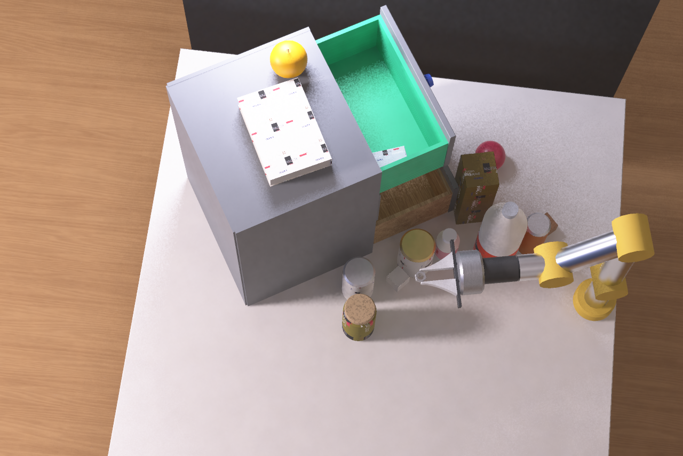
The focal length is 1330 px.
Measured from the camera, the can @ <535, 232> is 2.72 m away.
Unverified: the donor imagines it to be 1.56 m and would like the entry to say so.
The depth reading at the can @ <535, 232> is 2.72 m.
